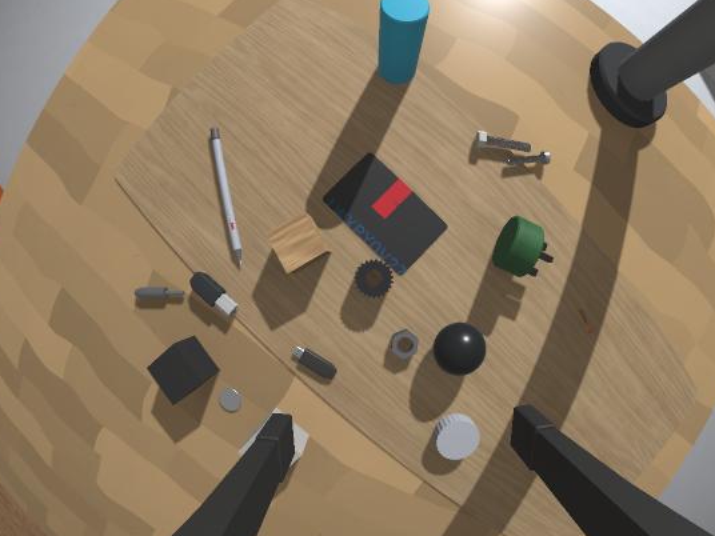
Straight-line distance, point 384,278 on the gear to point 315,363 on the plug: 9 centimeters.
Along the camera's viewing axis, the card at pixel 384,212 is 28 centimeters out.
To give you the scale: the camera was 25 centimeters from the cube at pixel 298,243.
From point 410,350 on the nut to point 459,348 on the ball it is 4 centimeters.
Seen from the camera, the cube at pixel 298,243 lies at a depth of 25 centimeters.
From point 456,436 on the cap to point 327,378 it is 11 centimeters.
